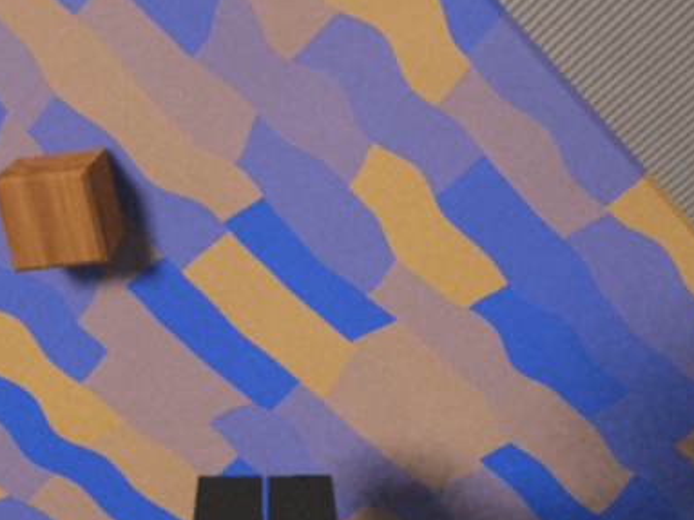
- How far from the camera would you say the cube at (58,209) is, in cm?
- roughly 16.9cm
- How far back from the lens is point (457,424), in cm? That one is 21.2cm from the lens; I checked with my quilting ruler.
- 21.2cm
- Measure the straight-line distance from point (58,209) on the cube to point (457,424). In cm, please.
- roughly 10.6cm
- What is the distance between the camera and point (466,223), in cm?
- roughly 19.4cm
